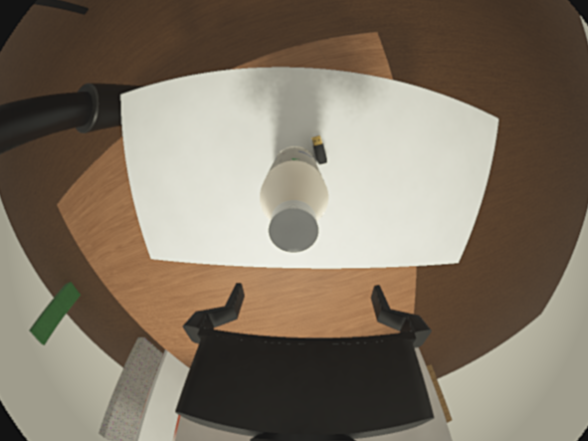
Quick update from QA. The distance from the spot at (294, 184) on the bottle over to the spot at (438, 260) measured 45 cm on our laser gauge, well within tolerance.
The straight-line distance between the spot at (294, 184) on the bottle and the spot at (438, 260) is 45 cm.
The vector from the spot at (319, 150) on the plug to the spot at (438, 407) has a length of 73 cm.
